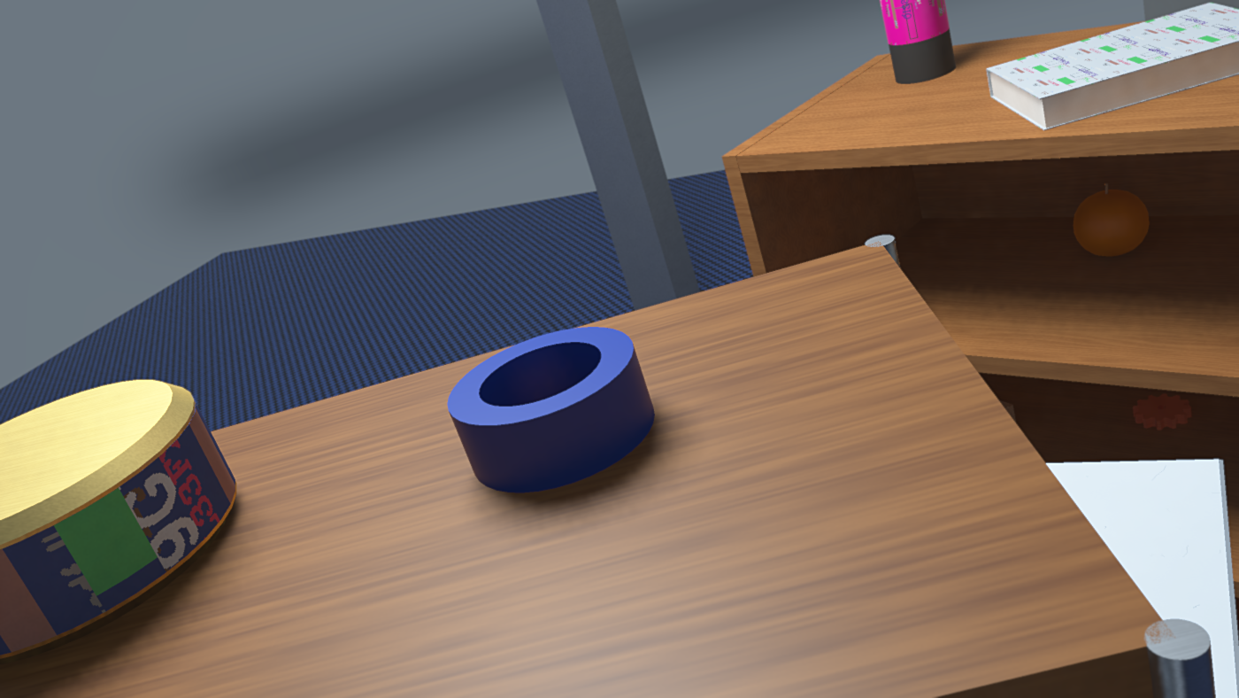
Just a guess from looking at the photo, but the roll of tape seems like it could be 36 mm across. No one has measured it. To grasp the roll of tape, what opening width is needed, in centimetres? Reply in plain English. The true width of the roll of tape is 4.6 cm.
